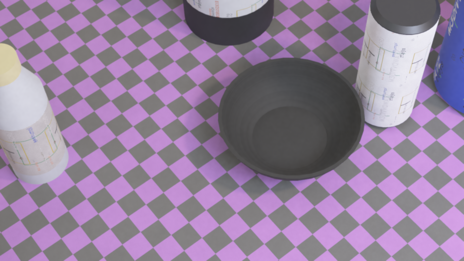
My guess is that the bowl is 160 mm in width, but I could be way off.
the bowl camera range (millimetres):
695
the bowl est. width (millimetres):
122
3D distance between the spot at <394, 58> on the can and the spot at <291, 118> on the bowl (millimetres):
123
